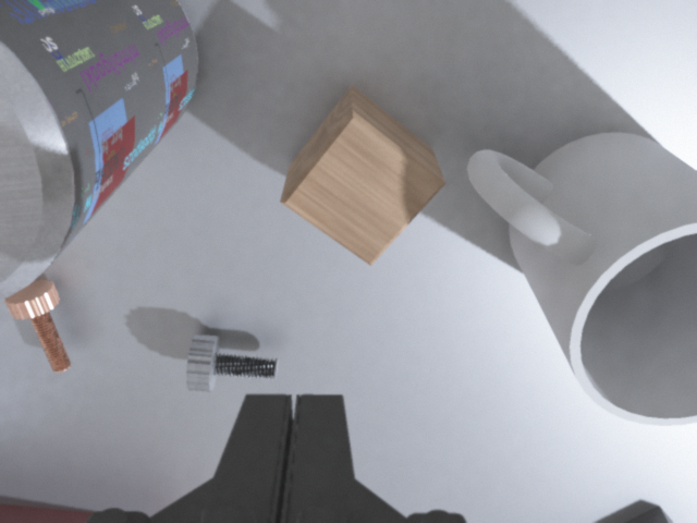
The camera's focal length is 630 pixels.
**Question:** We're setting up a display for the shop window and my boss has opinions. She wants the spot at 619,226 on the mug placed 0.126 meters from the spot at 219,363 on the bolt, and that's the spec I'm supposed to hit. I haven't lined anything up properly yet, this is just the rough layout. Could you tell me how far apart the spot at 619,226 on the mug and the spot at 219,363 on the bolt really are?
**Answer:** 0.167 meters

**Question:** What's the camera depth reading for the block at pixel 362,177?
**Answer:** 0.204 meters

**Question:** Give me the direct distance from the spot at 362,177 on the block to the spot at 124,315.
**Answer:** 0.134 meters

